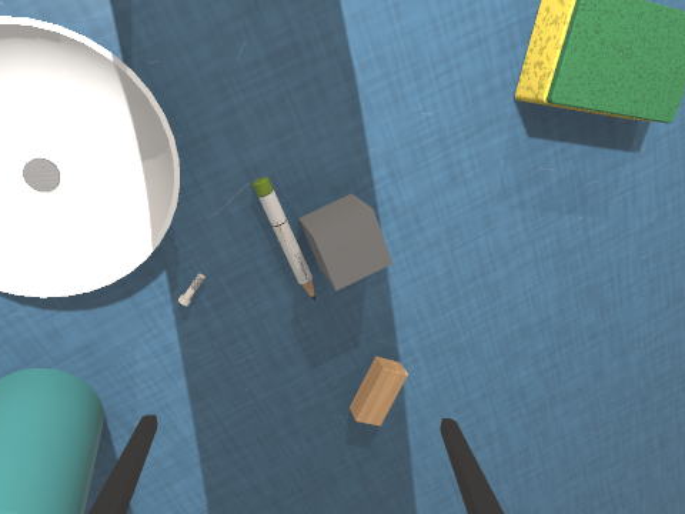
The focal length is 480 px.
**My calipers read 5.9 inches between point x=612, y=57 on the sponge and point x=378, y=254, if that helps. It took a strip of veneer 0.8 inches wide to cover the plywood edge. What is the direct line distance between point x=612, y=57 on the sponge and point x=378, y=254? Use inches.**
5.9 inches.

